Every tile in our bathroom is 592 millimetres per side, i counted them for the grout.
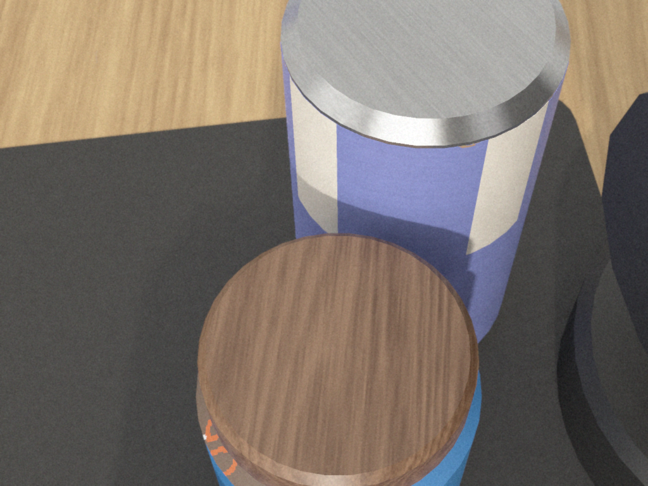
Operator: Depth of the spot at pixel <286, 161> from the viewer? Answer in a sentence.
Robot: The z-distance from the camera to the spot at pixel <286, 161> is 355 millimetres.
